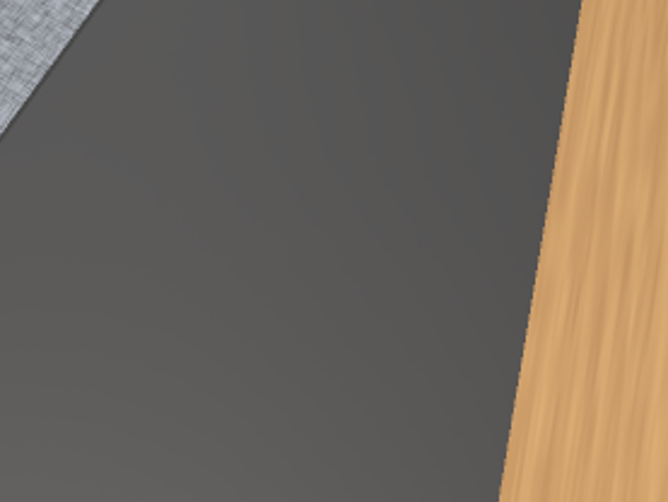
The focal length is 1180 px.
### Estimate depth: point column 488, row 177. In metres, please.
about 0.206 m

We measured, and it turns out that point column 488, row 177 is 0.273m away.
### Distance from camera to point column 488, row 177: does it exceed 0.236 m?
yes

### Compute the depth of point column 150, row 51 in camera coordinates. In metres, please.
about 0.289 m

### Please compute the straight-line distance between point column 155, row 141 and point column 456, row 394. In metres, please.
about 0.093 m

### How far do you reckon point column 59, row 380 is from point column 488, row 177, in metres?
about 0.108 m

